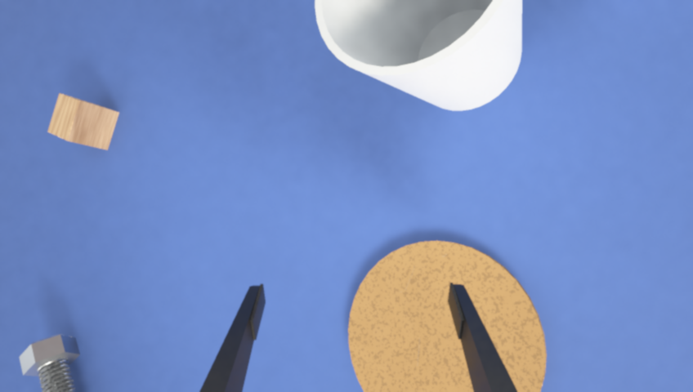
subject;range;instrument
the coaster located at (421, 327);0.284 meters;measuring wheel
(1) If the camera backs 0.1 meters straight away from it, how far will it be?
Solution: That would be 0.384 meters.
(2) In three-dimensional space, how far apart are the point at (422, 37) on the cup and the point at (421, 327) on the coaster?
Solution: 0.198 meters
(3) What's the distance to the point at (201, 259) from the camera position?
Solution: That's 0.398 meters.
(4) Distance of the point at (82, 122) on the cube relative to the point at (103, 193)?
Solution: Straight line: 0.079 meters.
